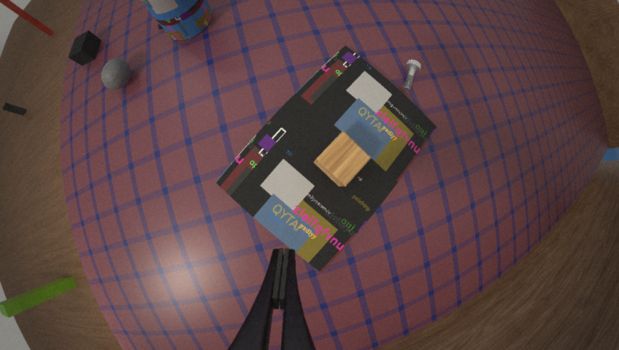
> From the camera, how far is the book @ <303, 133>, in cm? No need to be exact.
22 centimetres
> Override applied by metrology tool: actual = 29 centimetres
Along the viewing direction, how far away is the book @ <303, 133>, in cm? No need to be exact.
29 centimetres
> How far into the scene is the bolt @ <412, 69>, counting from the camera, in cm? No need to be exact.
31 centimetres
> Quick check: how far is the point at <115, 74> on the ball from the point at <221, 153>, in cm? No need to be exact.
24 centimetres
